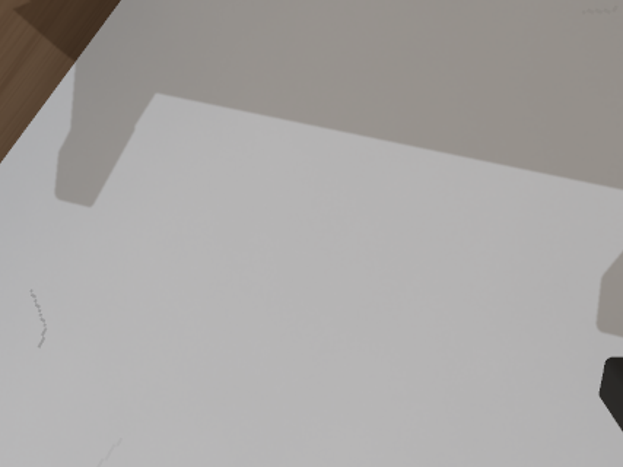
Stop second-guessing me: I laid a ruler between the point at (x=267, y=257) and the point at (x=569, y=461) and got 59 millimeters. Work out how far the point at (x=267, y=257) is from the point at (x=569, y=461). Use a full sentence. The 3D distance between the point at (x=267, y=257) and the point at (x=569, y=461) comes to 59 millimeters.
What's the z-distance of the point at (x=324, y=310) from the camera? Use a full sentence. The z-distance from the camera to the point at (x=324, y=310) is 130 millimeters.
